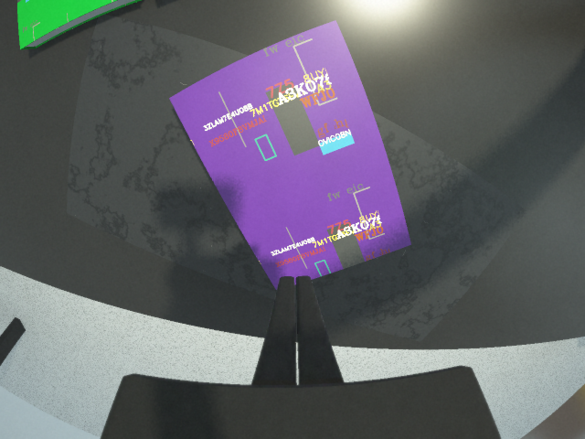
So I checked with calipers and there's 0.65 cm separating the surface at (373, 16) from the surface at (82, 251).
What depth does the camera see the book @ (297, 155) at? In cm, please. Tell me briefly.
I'd say 22.8 cm.

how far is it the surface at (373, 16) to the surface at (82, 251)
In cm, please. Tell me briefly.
It looks closer to 40.5 cm, so I'd double-check that 0.65 cm.

